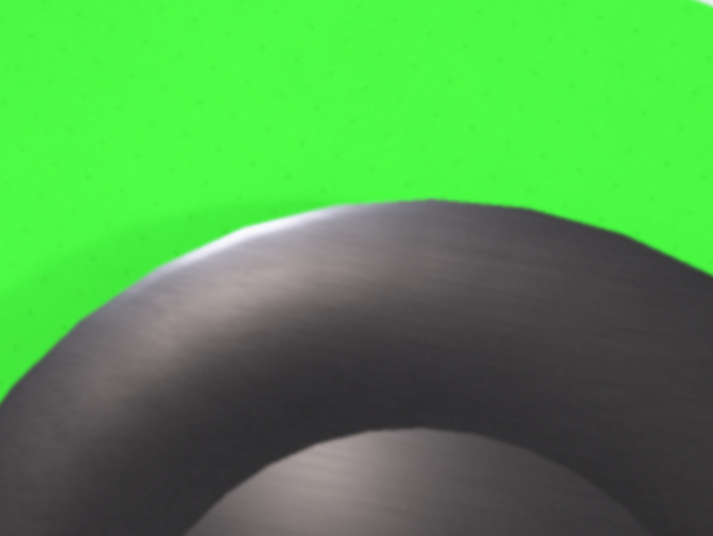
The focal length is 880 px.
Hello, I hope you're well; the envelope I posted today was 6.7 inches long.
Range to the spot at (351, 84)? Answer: 9.4 inches.
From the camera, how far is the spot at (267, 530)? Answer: 8.5 inches.
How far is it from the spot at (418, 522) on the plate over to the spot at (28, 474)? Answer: 3.8 inches.
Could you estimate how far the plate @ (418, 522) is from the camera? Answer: 8.6 inches.
